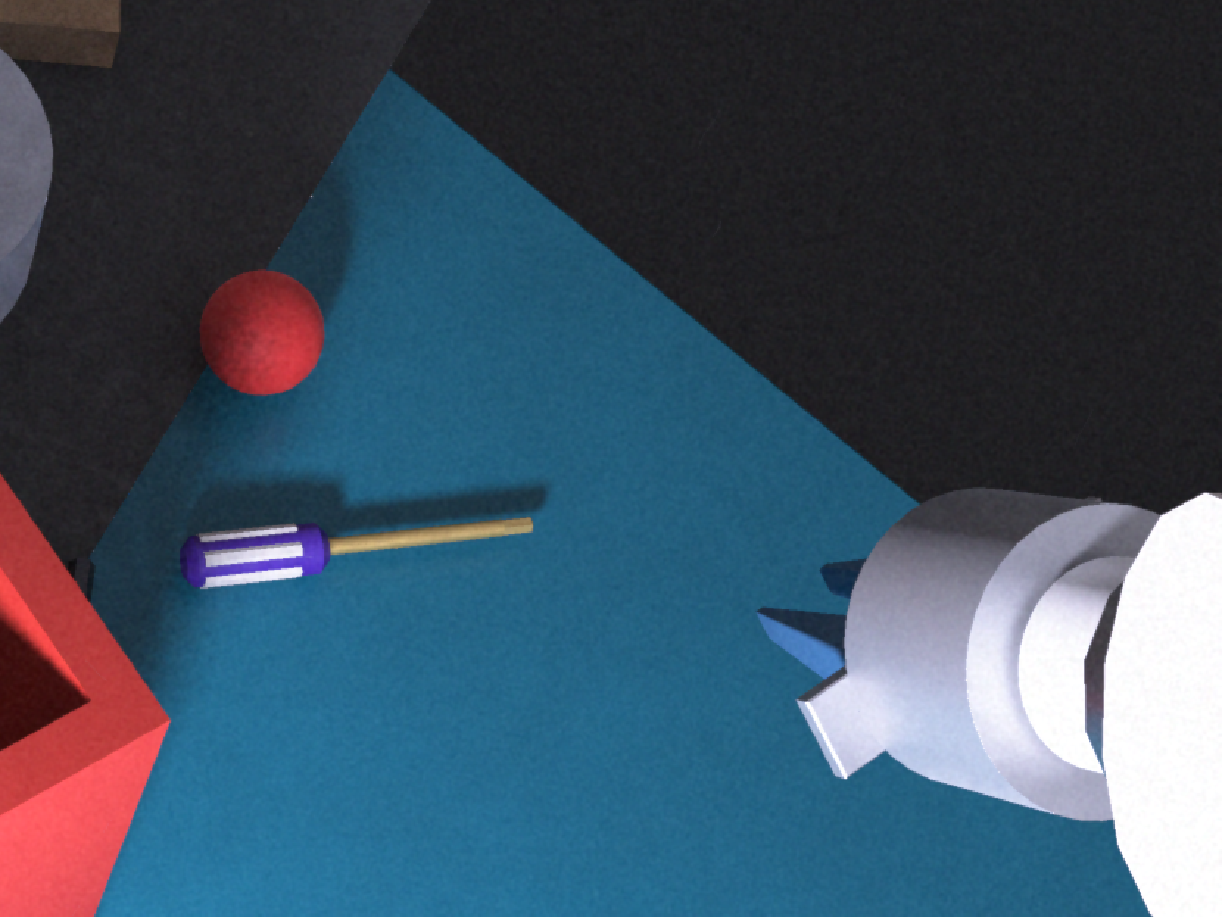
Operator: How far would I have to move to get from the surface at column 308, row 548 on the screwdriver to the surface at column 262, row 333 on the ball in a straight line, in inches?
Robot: about 2.7 inches
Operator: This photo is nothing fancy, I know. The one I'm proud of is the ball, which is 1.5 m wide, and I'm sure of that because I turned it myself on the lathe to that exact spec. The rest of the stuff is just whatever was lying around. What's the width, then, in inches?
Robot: I think there's been a mix-up: it looks like 1.5 inches, not 1.5 m.
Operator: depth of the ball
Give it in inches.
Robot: about 40.1 inches
